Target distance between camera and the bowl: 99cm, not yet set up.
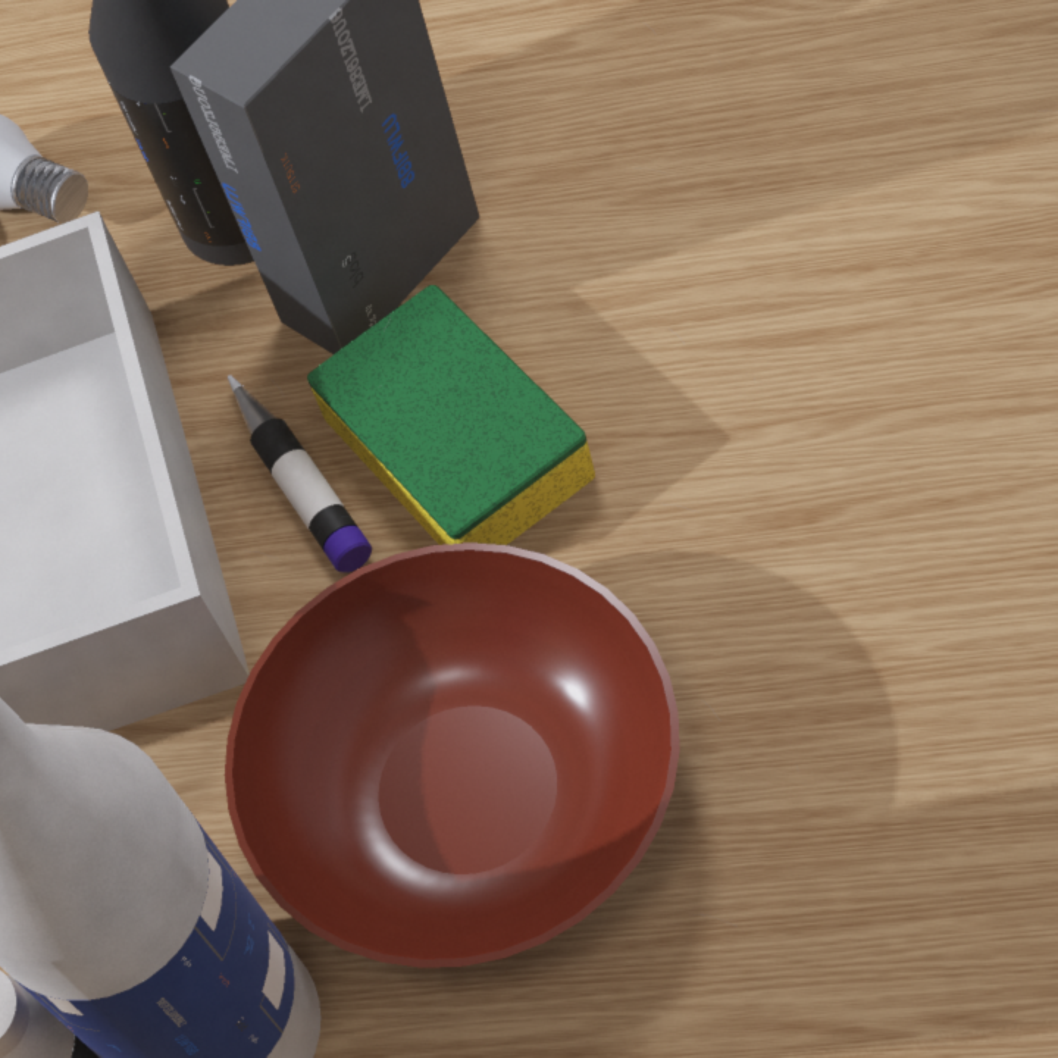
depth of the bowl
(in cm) About 85cm
